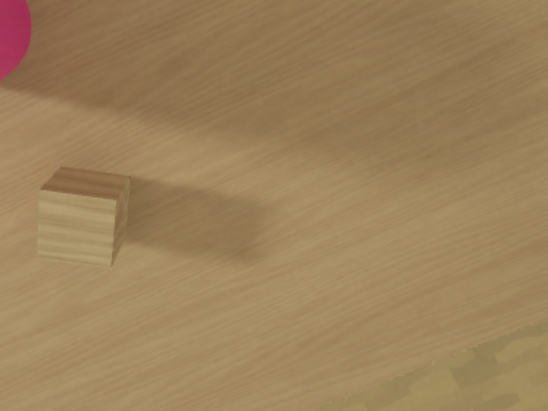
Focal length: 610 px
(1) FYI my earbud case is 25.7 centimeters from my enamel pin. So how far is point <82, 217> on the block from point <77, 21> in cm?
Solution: 9.2 centimeters
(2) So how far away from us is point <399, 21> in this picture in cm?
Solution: 28.4 centimeters
